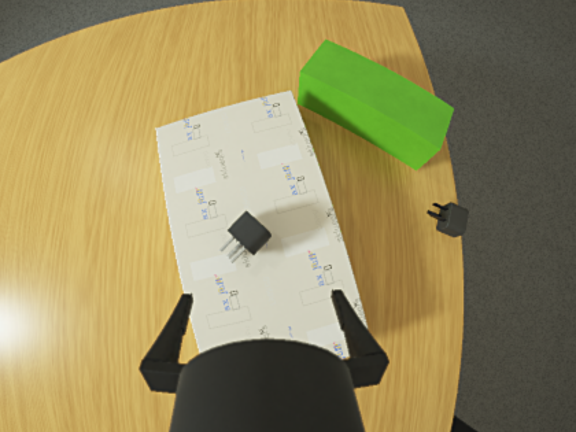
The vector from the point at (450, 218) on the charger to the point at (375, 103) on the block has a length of 138 mm.
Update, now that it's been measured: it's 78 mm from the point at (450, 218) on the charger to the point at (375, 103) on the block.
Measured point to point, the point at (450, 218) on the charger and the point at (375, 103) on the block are 78 mm apart.
